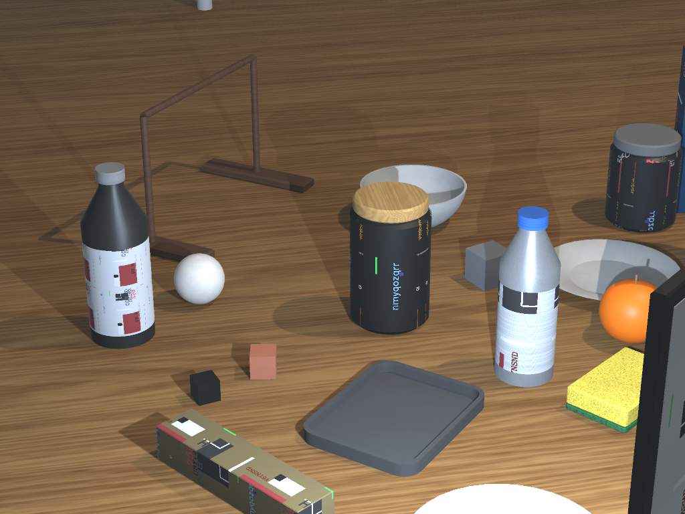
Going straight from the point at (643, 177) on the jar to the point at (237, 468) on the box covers 73 cm.
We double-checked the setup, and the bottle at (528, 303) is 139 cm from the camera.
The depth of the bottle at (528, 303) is 139 cm.
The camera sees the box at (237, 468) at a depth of 124 cm.
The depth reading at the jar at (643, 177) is 172 cm.
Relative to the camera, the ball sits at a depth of 156 cm.
